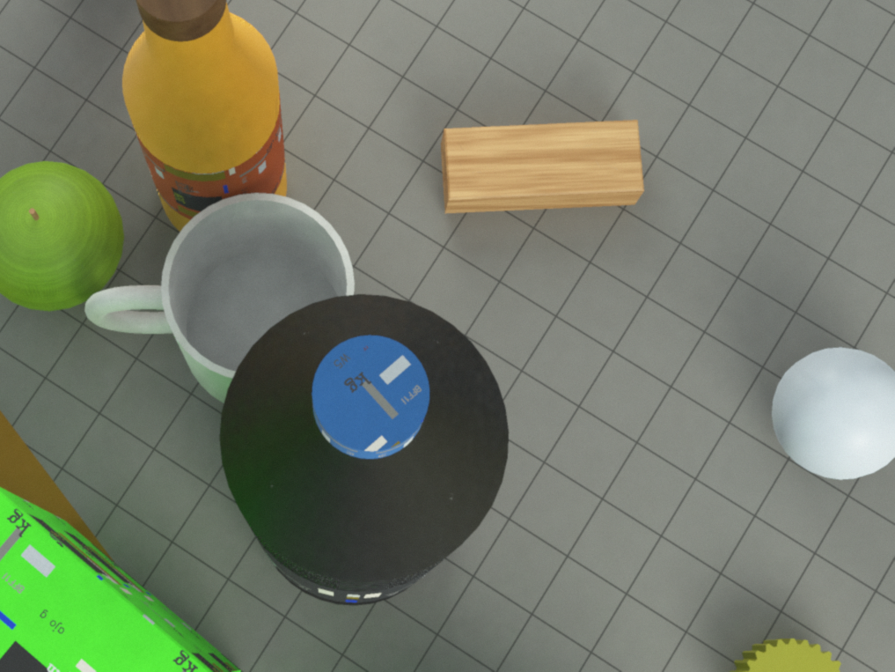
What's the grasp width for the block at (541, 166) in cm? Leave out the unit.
3.8
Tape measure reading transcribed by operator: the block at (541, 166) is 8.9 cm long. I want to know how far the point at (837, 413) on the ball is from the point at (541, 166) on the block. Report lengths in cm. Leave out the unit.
16.6
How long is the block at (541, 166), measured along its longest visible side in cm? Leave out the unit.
8.9
